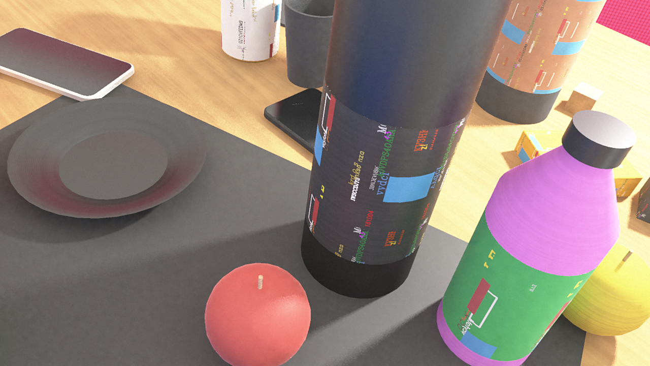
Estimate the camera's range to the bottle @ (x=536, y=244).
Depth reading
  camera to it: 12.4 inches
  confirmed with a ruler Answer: 12.4 inches
